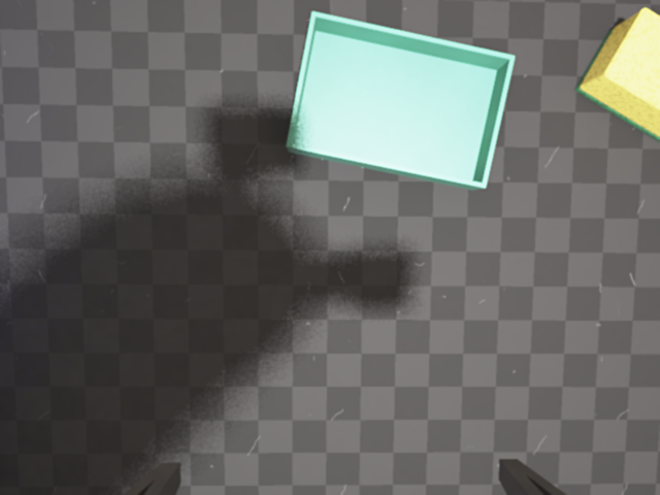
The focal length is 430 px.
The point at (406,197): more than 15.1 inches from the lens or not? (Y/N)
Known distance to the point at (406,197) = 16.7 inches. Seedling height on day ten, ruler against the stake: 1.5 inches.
Y.
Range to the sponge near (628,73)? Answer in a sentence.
In camera coordinates, the sponge near (628,73) has a depth of 14.7 inches.
